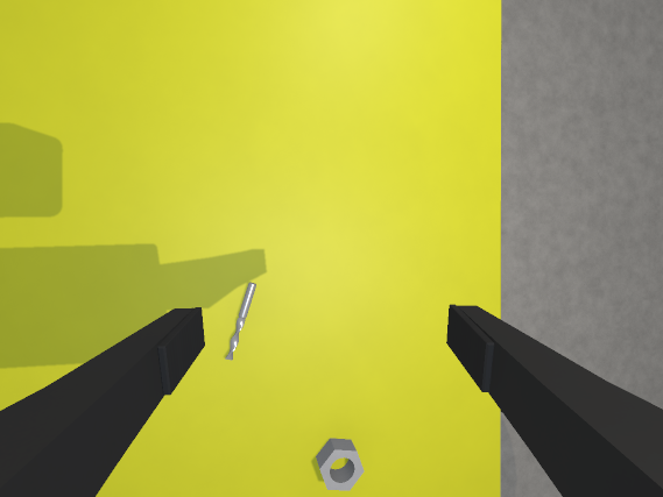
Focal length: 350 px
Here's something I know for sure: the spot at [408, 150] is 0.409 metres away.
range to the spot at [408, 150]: 0.409 metres
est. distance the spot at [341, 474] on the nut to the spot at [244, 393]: 0.142 metres
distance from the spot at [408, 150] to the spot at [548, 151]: 1.646 metres
